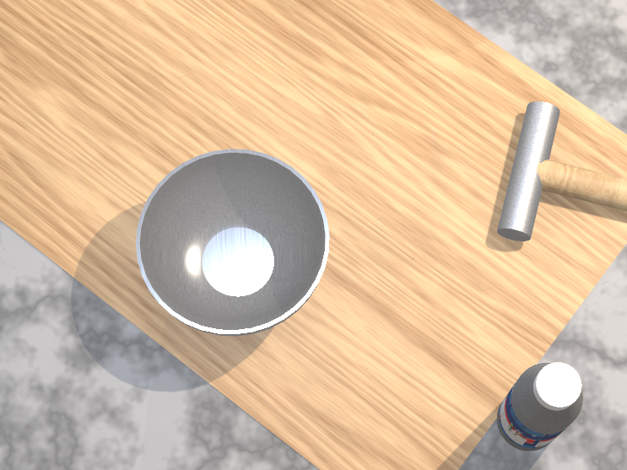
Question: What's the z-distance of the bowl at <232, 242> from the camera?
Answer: 1056 millimetres.

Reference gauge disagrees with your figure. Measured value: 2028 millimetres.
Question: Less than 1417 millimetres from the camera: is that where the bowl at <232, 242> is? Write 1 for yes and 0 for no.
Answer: 0

